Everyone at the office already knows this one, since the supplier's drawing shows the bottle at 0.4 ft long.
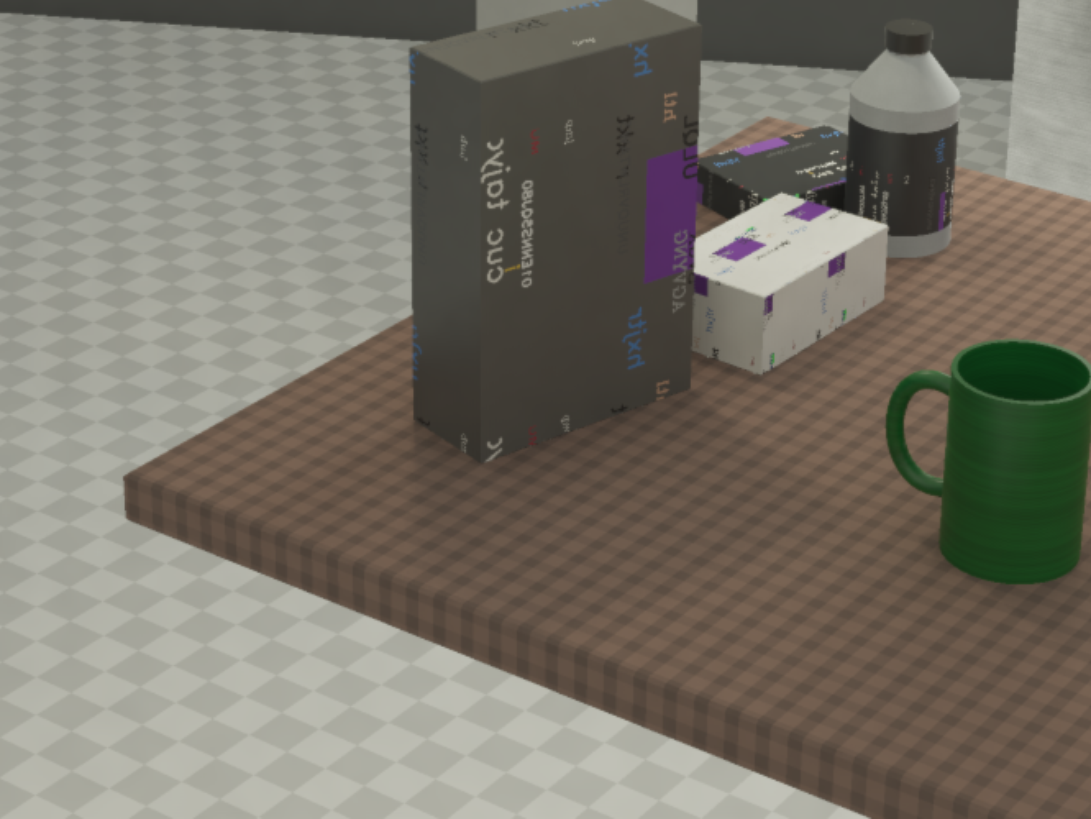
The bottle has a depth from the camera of 4.7 ft.
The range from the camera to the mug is 3.7 ft.
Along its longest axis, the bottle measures 0.4 ft.
